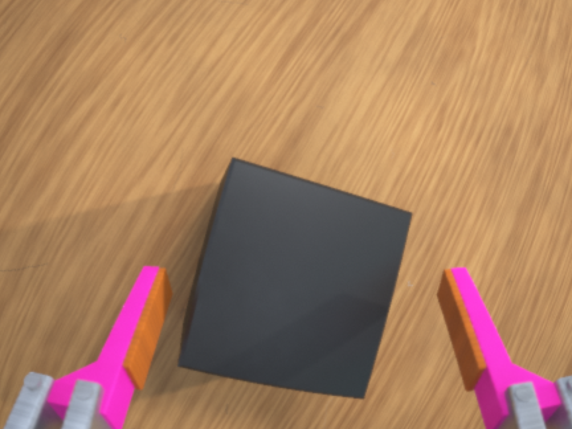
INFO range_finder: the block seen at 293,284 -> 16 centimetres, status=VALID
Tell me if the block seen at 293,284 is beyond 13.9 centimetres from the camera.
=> yes
